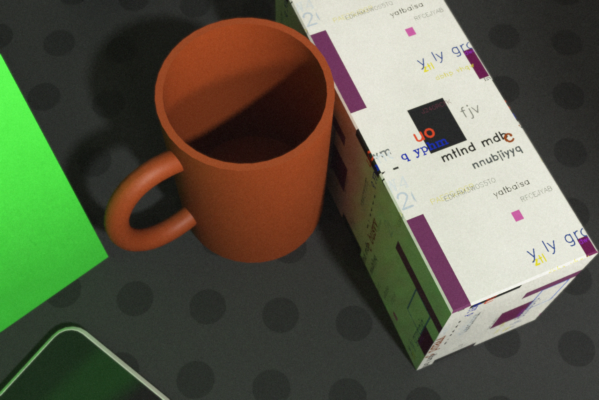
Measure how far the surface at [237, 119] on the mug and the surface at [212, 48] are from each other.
6.2 centimetres
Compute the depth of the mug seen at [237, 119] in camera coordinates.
39.8 centimetres
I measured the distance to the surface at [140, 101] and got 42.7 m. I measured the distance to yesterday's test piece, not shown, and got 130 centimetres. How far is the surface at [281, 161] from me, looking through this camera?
30.6 centimetres
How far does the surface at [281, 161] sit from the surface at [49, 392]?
14.8 centimetres
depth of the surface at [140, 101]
It looks closer to 42.7 centimetres, so I'd double-check that 42.7 m.
